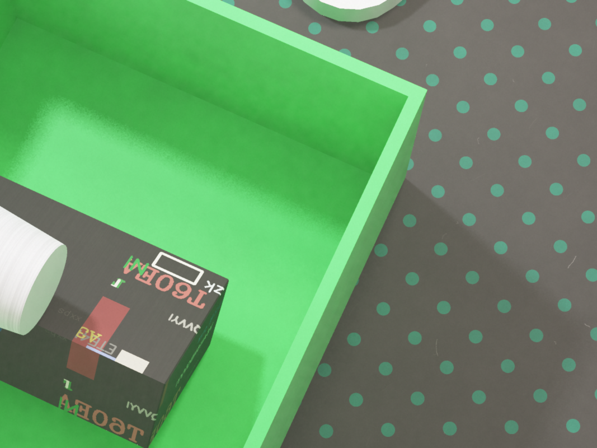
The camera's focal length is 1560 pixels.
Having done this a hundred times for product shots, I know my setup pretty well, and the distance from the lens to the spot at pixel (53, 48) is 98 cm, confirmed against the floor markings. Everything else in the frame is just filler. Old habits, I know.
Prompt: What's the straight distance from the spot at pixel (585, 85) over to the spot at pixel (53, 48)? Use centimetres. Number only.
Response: 33.5

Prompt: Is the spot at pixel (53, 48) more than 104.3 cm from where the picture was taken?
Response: No

